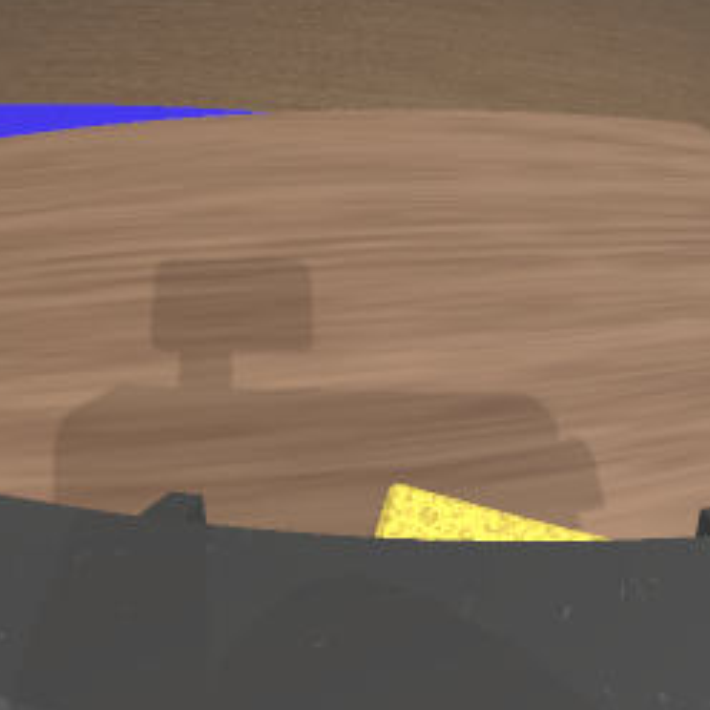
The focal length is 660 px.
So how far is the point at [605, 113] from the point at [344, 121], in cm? Approximately 144.6 cm
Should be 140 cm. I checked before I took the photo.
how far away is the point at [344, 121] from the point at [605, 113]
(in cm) 140 cm
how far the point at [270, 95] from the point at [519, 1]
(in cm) Approximately 91.7 cm
